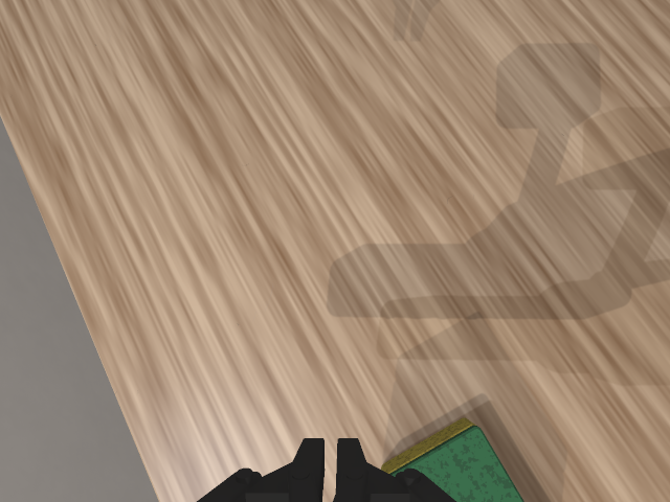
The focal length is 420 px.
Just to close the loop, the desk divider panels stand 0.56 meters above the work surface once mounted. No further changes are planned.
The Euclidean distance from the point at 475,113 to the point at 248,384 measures 0.235 meters.
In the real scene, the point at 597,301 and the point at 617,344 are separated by 0.027 meters, point to point.
